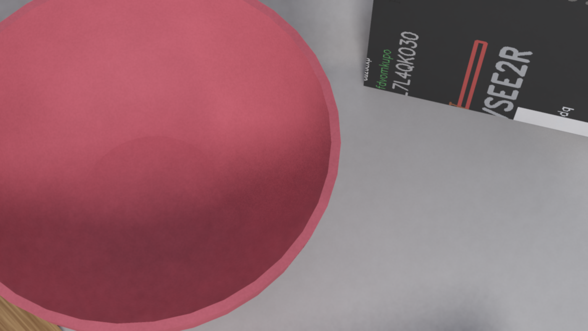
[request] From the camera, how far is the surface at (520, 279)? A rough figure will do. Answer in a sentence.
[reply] The surface at (520, 279) sits 0.38 meters from the camera.
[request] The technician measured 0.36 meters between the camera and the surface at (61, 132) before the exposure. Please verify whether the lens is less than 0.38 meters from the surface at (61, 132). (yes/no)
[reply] yes
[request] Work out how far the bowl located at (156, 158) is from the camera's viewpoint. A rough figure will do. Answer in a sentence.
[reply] The distance between the lens and the bowl located at (156, 158) is 0.36 meters.
